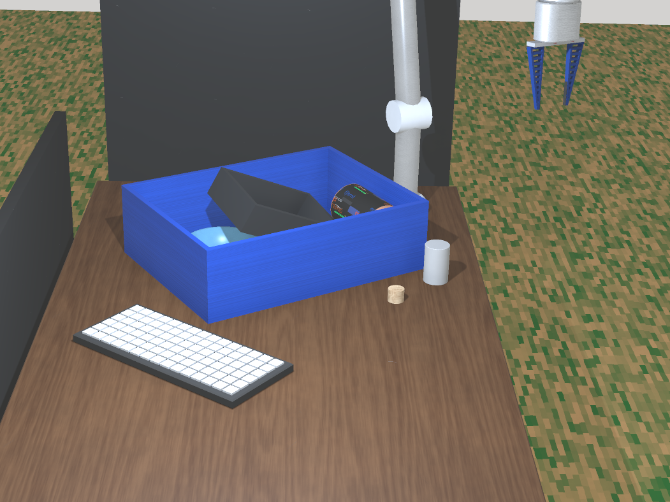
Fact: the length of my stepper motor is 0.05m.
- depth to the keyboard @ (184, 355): 1.85m
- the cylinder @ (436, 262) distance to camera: 2.1m
